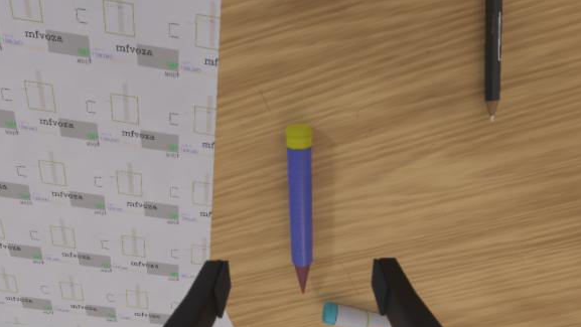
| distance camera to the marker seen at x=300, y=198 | 8 inches. |
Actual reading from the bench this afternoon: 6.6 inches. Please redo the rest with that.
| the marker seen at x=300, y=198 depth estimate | 6.6 inches. |
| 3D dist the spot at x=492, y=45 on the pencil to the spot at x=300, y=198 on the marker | 4.9 inches. |
